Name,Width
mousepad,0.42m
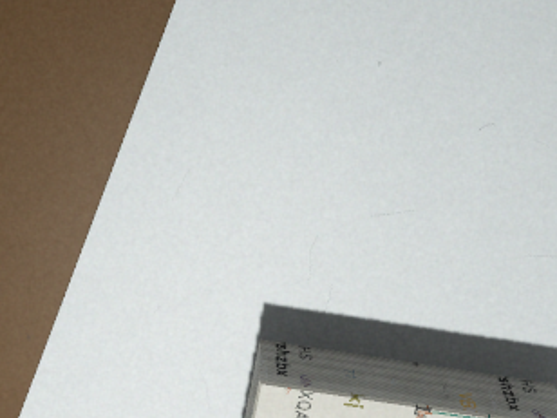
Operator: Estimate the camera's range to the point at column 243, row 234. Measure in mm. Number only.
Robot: 316
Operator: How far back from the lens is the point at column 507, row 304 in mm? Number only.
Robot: 327
